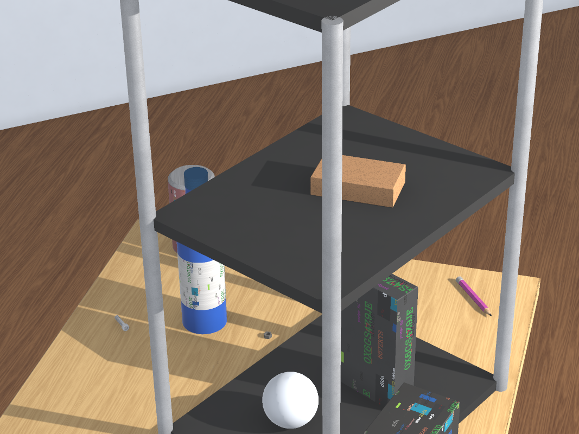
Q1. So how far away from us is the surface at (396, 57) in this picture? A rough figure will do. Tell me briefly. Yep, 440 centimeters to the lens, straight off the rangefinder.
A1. The answer is 440 centimeters.

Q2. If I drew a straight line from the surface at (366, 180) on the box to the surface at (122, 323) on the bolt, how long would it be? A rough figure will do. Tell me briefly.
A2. I get 49 centimeters.

